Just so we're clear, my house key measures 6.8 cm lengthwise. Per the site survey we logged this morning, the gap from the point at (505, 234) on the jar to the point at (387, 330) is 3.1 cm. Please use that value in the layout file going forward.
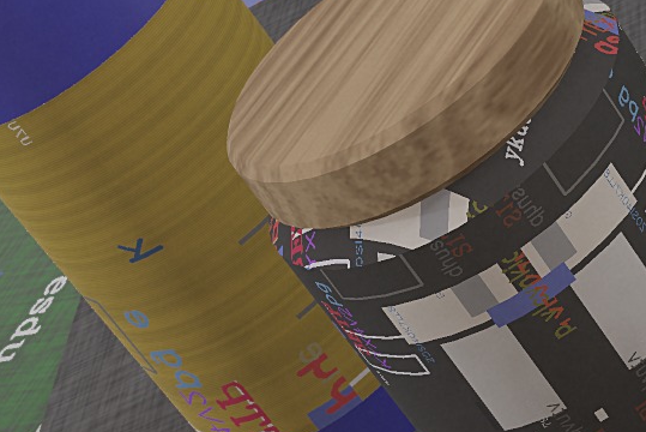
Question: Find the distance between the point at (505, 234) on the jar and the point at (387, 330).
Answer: 3.1 cm

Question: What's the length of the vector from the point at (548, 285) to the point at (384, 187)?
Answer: 3.3 cm

